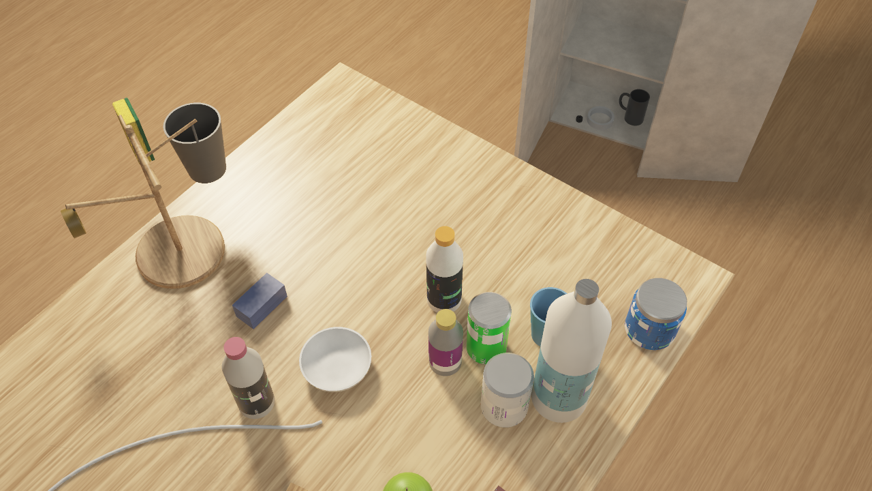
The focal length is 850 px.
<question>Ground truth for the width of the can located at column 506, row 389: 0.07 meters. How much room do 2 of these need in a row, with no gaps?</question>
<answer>0.14 meters</answer>
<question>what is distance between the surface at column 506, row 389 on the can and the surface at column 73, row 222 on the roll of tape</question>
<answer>0.71 meters</answer>
